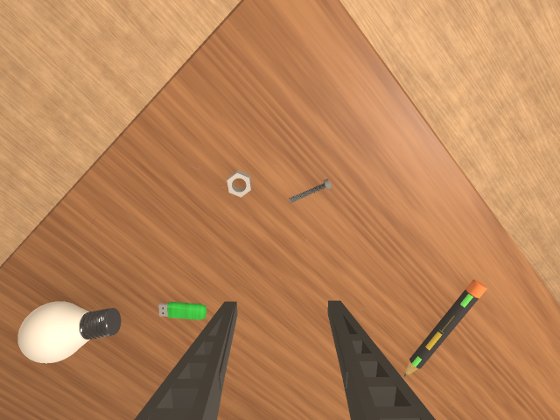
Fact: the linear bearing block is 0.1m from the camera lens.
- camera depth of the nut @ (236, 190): 0.286m
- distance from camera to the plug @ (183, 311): 0.329m
